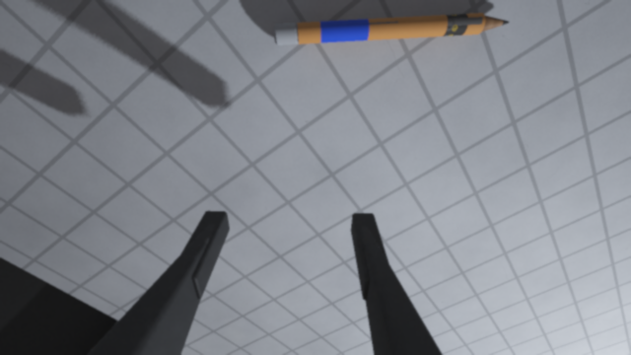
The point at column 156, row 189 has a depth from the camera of 15.7 centimetres.
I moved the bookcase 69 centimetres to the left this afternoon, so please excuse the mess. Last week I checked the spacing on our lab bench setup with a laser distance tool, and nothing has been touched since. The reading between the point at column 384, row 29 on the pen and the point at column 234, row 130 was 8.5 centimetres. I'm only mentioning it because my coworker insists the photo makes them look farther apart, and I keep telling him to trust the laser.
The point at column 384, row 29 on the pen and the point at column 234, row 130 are 8.5 centimetres apart.
